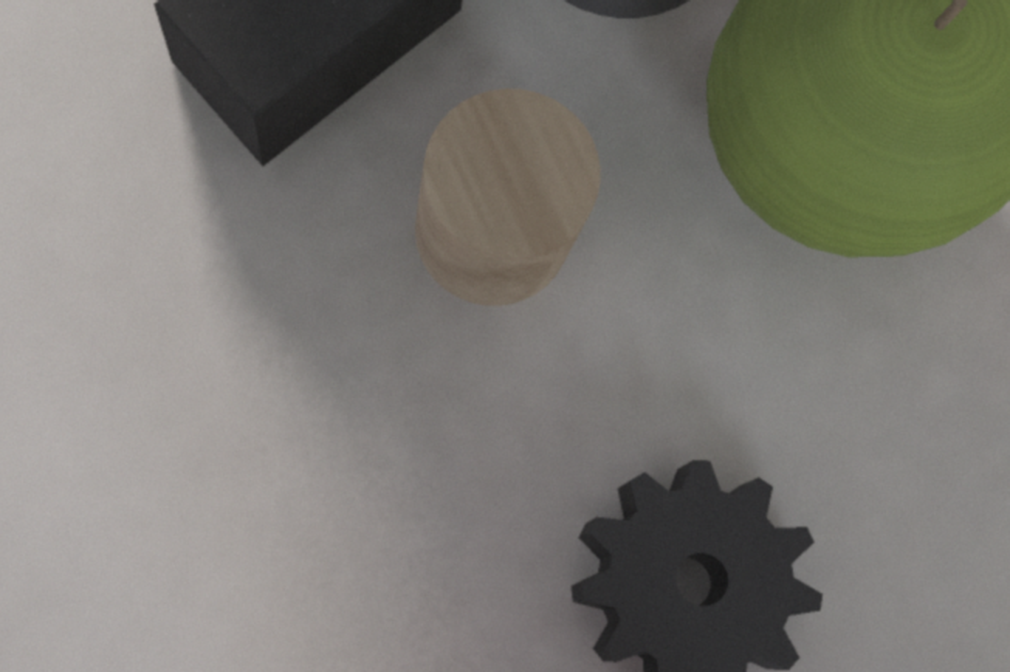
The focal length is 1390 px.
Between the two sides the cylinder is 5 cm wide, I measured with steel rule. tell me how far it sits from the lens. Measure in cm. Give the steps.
Physical size = 5.0 cm, as given
Endpoints: (425, 158), (578, 234)
Size in the image = sqrt((578 - 425)^2 + (234 - 158)^2) = 171 px
Distance = focal length * physical size / size in the image = 1390 * 5.0 / 171 = 40.6 cm
